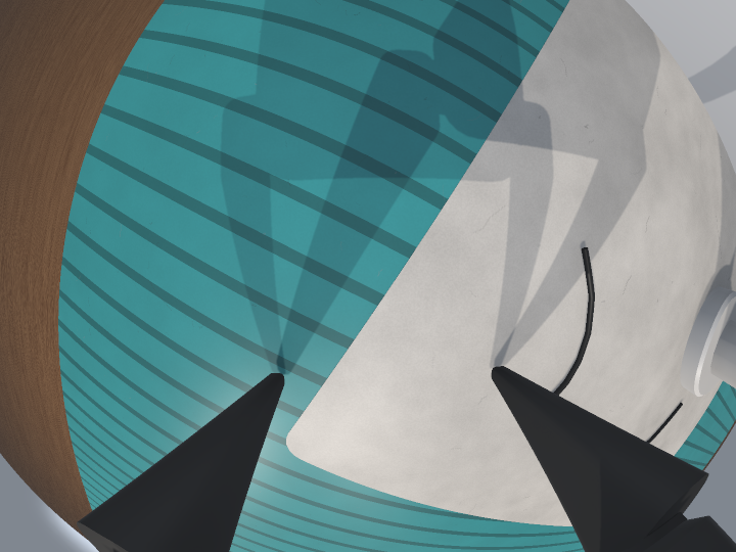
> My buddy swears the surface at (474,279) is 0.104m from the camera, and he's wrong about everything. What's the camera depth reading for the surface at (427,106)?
around 0.102m
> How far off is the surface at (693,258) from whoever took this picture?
around 0.116m
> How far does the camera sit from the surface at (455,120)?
around 0.103m
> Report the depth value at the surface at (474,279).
around 0.116m
